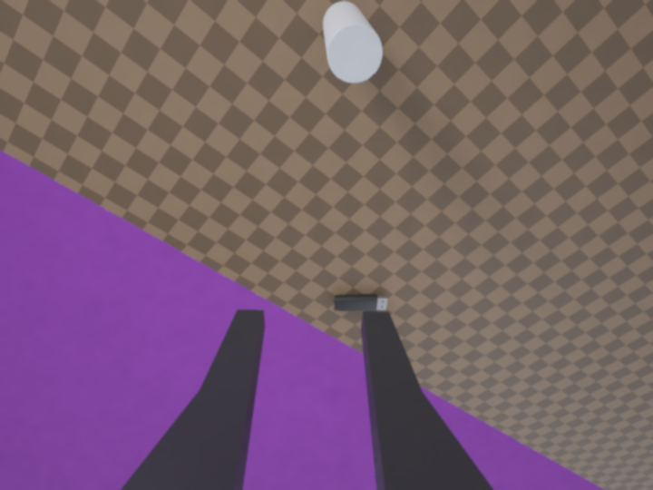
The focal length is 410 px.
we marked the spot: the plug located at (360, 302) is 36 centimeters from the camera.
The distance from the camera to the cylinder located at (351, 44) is 17.3 centimeters.
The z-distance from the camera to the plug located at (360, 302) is 36 centimeters.
